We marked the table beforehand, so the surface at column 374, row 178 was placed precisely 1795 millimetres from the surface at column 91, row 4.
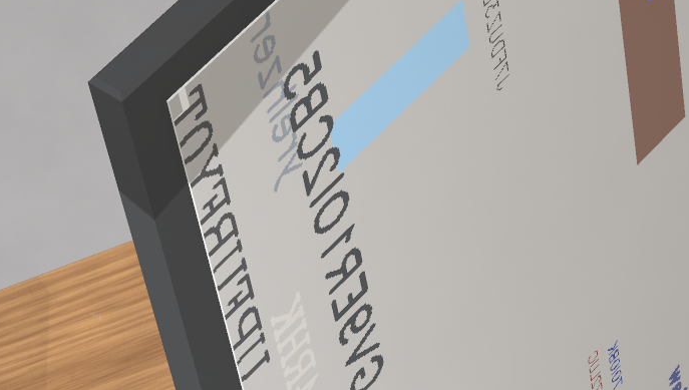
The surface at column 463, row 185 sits 726 millimetres from the camera.
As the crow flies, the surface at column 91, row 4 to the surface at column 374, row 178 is 1795 millimetres.
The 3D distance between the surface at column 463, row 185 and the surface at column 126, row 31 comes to 1742 millimetres.
